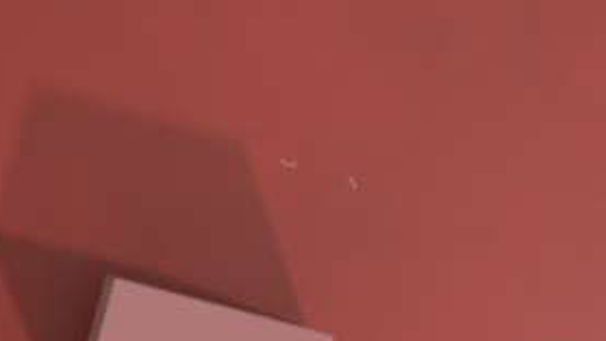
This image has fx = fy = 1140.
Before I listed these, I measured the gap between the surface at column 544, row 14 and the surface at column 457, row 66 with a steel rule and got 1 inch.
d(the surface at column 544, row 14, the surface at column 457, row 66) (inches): 1
